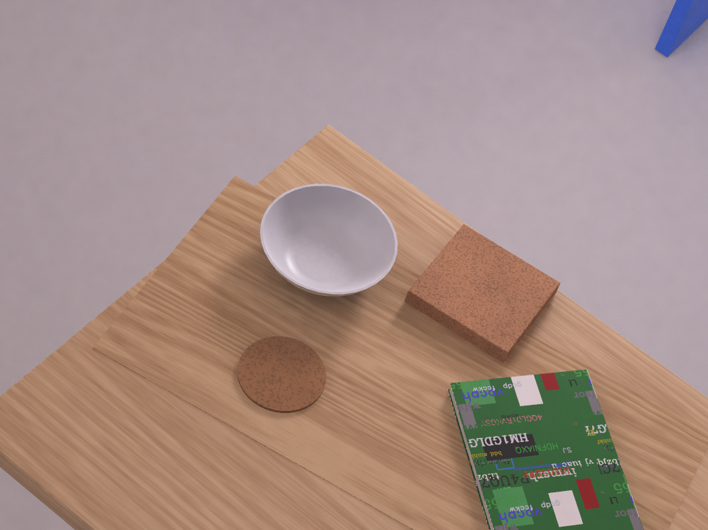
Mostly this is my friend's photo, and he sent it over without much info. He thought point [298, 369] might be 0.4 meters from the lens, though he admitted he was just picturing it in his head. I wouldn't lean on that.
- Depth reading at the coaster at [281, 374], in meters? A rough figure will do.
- 1.8 meters
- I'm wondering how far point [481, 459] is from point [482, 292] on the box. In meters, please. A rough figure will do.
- 0.2 meters
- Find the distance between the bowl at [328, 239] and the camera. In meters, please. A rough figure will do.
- 2 meters
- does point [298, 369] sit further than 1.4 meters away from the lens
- yes
